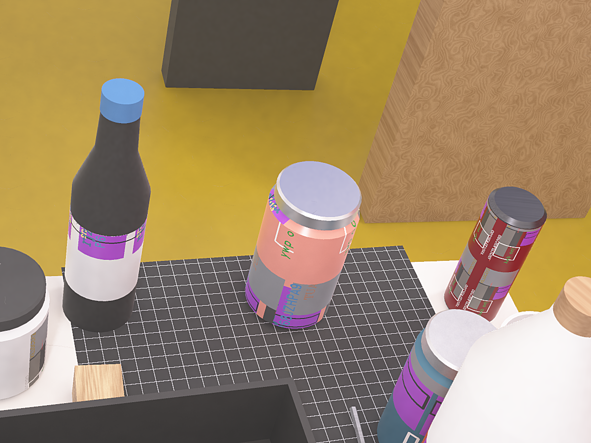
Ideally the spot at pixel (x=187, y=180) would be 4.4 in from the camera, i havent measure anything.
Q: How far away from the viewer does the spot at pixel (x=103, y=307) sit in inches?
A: 32.7
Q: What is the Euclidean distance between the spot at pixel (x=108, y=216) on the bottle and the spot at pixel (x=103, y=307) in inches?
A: 4.1
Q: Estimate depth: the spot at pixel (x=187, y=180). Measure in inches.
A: 91
